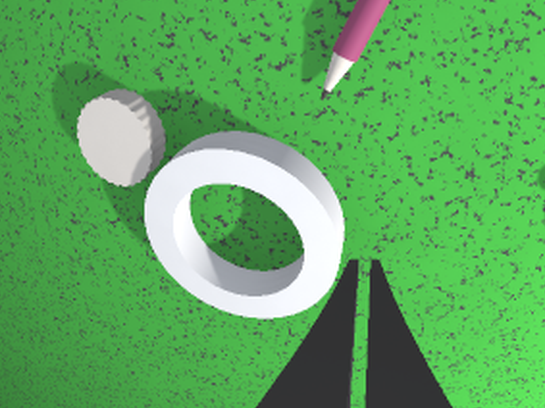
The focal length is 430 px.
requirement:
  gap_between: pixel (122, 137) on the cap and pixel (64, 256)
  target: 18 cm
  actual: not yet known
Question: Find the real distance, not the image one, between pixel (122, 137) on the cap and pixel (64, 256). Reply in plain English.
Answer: Roughly 15.5 cm.

